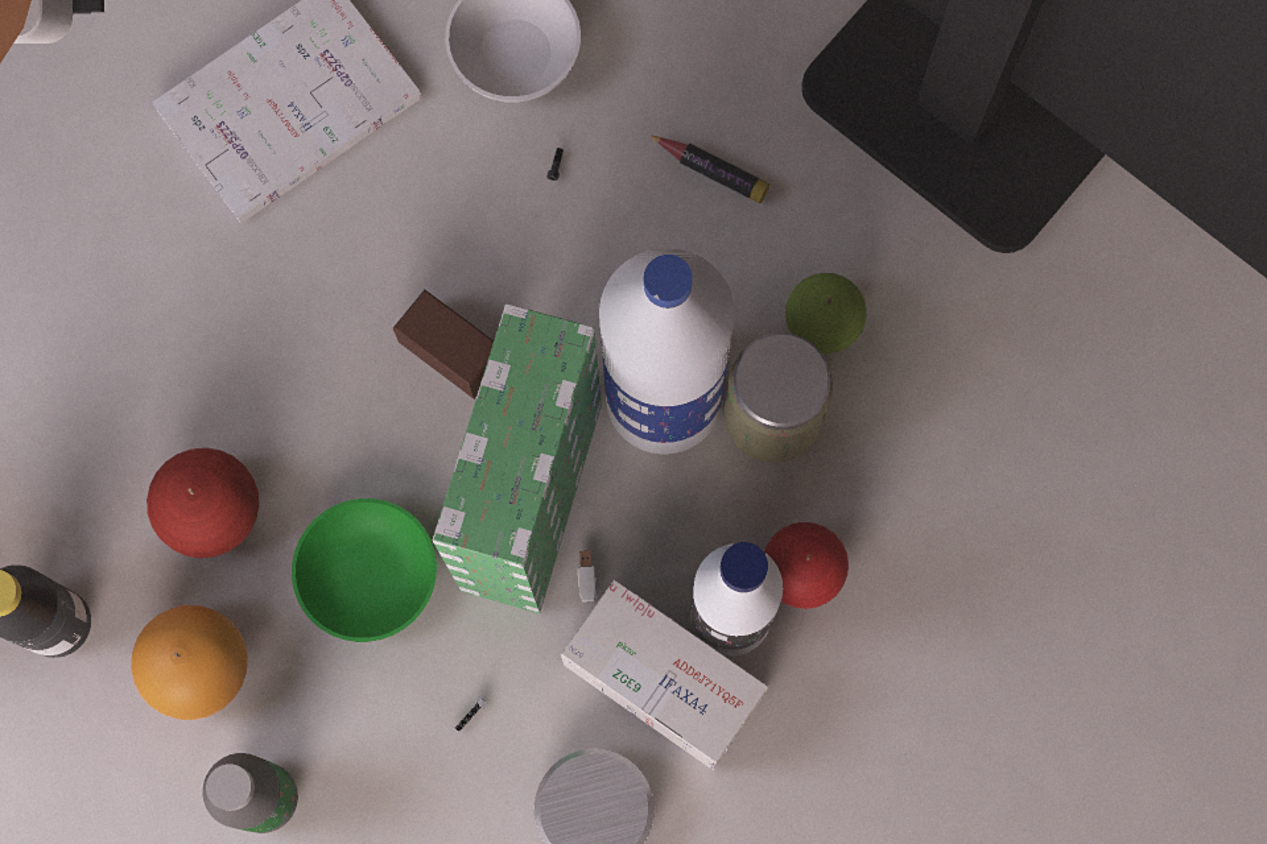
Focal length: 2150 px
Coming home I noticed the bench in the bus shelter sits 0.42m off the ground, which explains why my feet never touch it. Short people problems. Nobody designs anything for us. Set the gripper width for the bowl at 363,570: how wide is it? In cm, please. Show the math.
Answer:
Distance from the camera ~ 157.7 cm
Edges: (292, 570), (436, 570)
Span in the image = 436 - 292 = 144 px
True span = distance from the camera * span in the image / focal length = 157.7 * 144 / 2150 = 10.6 cm
